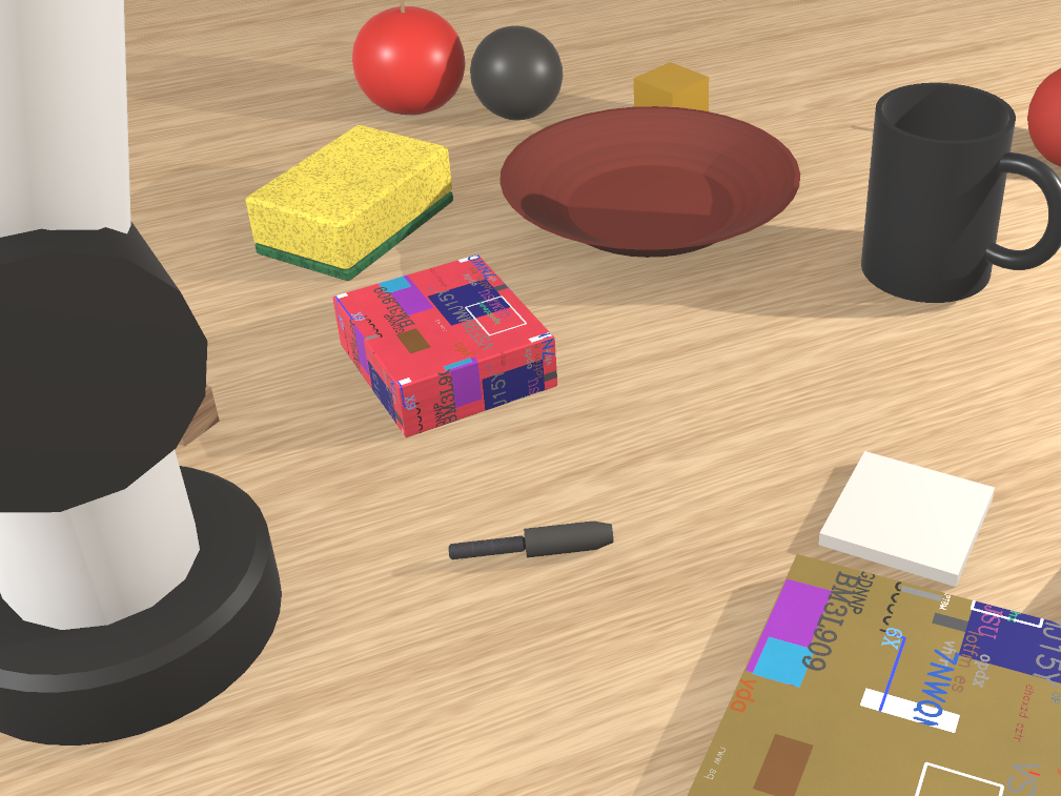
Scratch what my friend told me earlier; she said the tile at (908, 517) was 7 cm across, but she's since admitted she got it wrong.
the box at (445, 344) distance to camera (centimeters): 62
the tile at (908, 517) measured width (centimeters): 6
